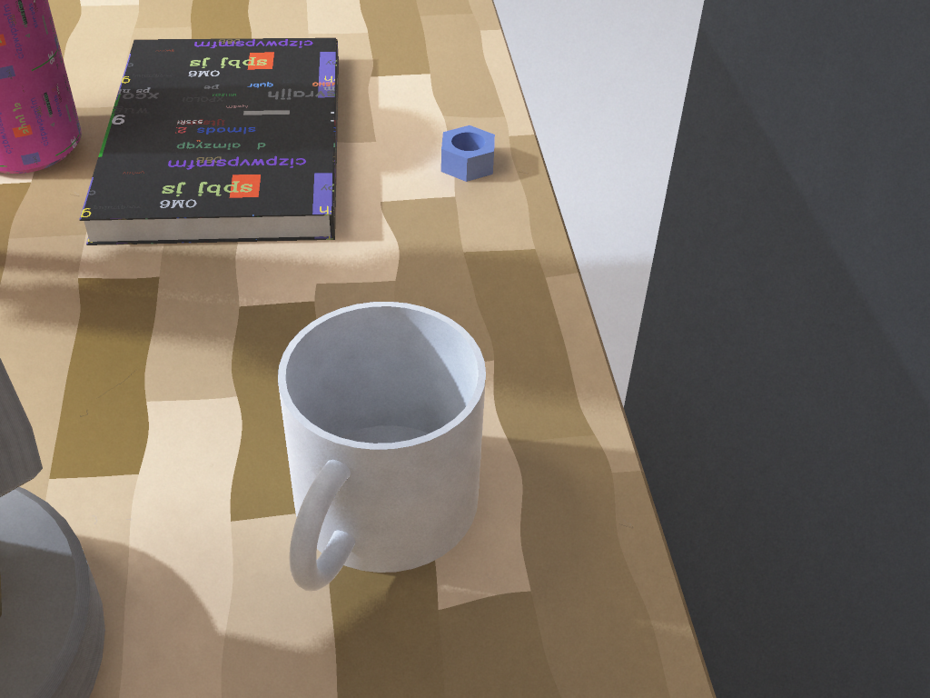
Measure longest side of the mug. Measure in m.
0.113 meters
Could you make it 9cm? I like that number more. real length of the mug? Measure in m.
0.113 meters
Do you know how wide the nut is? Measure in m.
0.031 meters
